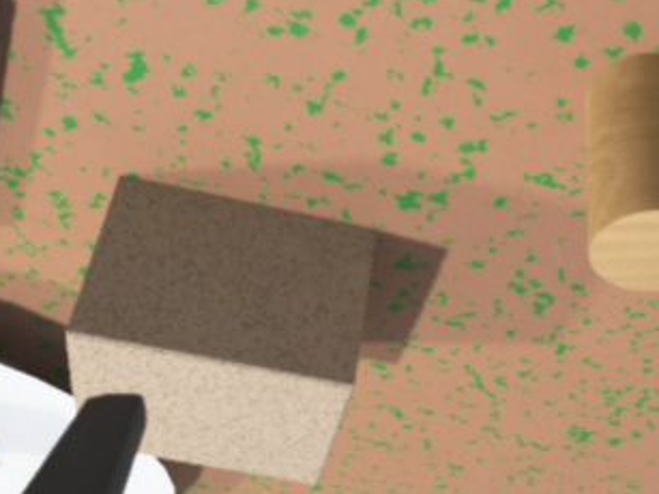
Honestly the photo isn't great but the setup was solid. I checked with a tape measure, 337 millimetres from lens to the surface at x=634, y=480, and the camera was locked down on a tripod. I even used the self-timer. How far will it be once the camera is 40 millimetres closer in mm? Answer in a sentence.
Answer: It works out to 297 millimetres.
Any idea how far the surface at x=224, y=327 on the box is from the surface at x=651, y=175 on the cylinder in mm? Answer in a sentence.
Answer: I get 100 millimetres.
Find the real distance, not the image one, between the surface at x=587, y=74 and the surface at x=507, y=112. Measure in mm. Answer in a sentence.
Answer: I get 19 millimetres.
